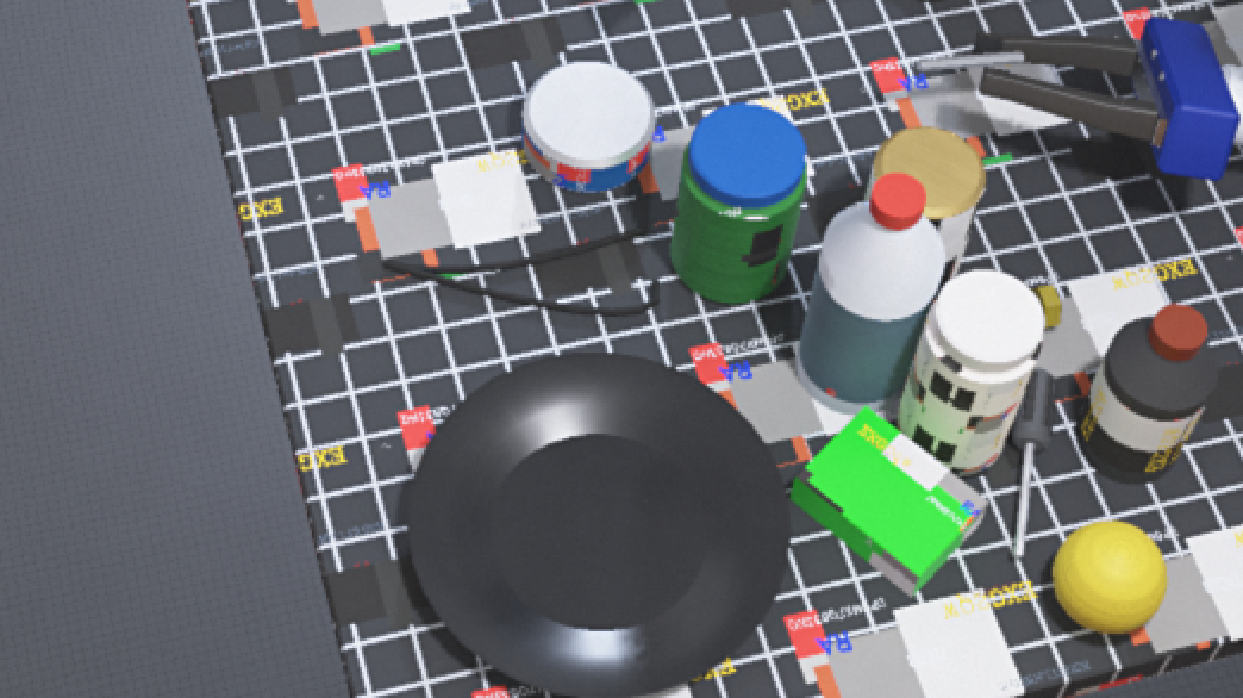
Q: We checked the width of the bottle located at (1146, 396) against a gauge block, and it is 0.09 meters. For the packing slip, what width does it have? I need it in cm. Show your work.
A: Actual size ~ 9.0 cm (your figure)
So the width is 9.0 cm.
